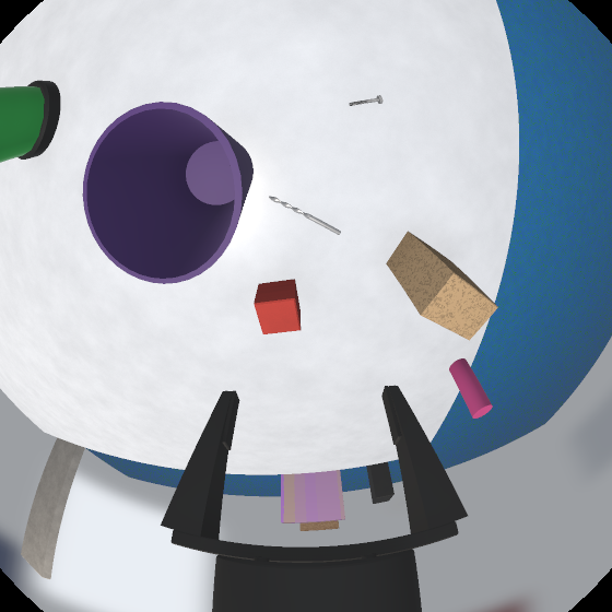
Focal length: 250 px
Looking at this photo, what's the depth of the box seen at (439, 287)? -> About 15 cm.
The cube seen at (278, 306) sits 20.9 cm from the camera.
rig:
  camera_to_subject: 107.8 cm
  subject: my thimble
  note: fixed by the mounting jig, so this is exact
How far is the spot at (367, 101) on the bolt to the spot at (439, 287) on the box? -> About 14.9 cm.
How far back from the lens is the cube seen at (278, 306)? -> 20.9 cm.
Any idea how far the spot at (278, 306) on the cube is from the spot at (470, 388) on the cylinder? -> About 27.8 cm.
